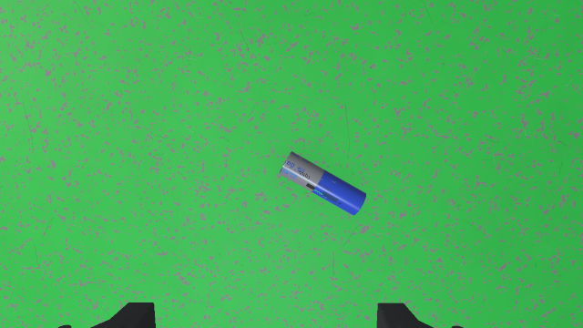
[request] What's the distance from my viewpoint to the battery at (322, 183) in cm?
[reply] 30.1cm
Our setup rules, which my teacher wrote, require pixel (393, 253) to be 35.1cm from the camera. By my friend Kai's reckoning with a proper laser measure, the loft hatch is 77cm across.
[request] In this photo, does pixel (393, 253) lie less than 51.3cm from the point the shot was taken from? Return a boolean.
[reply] true
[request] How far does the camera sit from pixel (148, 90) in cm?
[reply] 31.7cm
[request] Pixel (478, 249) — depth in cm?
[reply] 32.5cm
